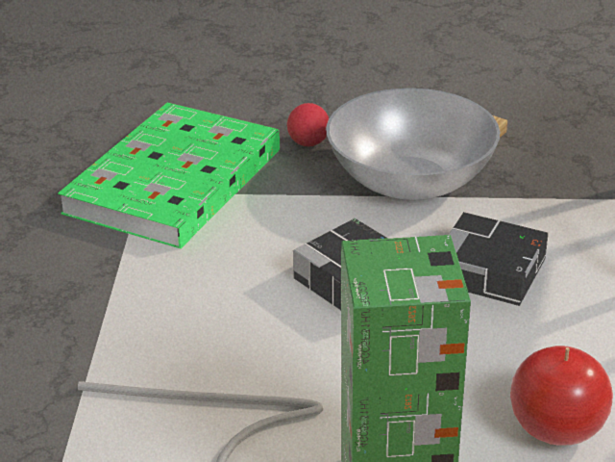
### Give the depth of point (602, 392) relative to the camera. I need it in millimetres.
860

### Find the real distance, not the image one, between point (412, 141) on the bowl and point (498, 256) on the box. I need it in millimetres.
228

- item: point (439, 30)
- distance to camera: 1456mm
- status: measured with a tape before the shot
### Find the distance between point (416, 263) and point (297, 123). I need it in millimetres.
484

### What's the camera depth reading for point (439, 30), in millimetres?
1456

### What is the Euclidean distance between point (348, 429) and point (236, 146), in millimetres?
456

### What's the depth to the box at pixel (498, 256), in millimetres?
1033

